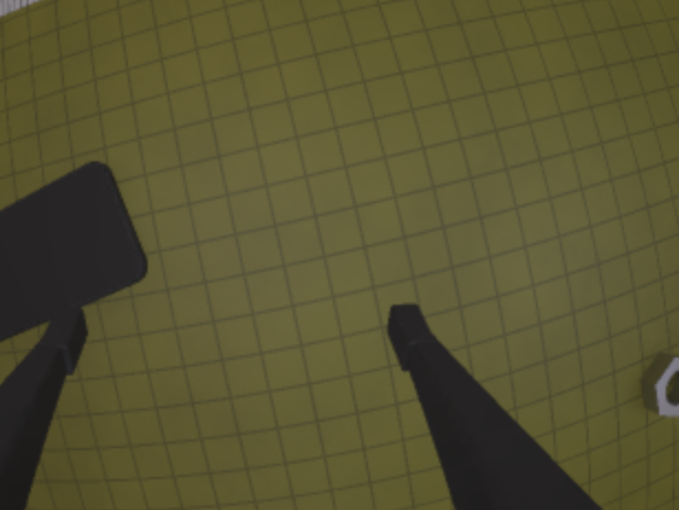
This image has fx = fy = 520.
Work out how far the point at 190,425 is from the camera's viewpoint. Approx. 25.8 cm.
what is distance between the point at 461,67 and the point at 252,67 Approx. 11.2 cm.
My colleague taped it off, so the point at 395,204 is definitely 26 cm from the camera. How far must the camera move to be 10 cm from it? 16 cm.
